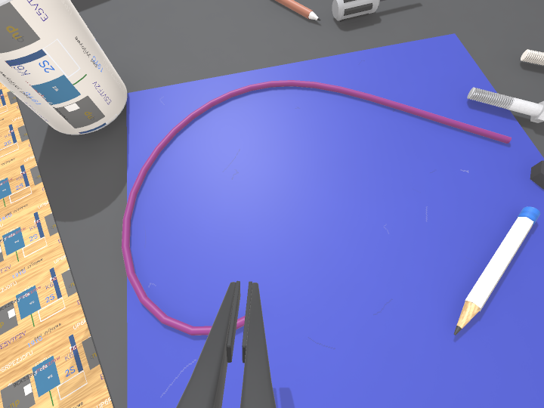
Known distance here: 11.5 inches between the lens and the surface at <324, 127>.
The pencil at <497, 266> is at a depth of 8.6 inches.
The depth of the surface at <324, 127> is 11.5 inches.
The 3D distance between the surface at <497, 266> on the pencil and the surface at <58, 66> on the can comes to 15.1 inches.
